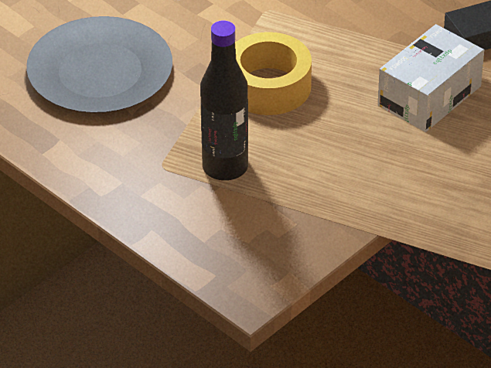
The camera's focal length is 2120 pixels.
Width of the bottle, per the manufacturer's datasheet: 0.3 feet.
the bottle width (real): 0.3 feet
